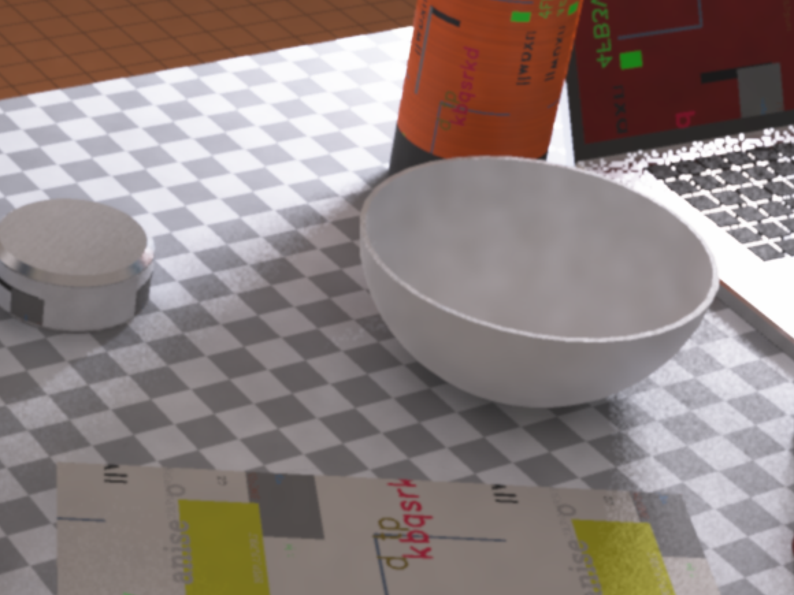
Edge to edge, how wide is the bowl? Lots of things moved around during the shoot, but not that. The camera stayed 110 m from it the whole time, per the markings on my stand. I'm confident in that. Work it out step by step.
110 m can't be right, so I'll go by the picture.
Depth ≈ 106.5 cm
Edges: (361, 262), (707, 305)
Size in pixels = √((707 − 361)² + (305 − 262)²) = 349 px
Focal length ≈ 2170 px
Physical size = depth × size in pixels / focal length = 106.5 × 349 / 2170 = 17.1 cm
